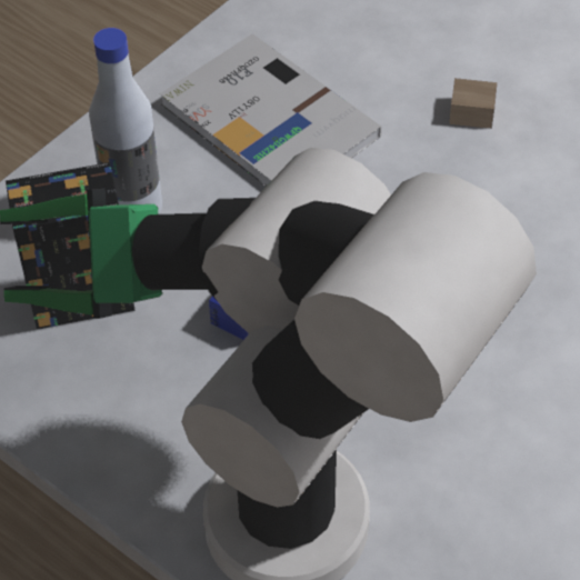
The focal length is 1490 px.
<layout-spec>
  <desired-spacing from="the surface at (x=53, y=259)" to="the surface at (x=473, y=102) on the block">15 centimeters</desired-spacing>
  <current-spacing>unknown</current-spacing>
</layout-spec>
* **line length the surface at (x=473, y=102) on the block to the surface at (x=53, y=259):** 50 centimeters.
